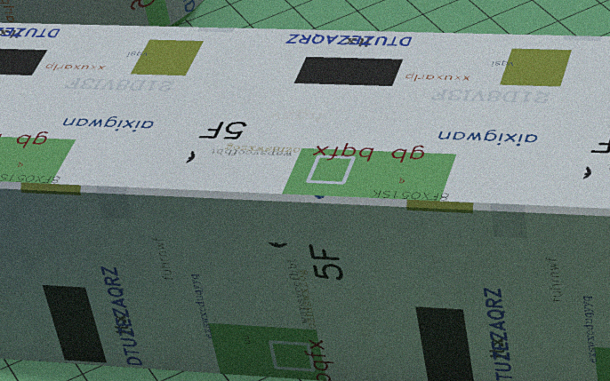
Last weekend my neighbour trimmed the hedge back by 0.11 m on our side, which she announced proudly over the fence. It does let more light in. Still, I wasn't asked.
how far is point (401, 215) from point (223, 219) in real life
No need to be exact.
0.03 m
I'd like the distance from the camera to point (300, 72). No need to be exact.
0.36 m
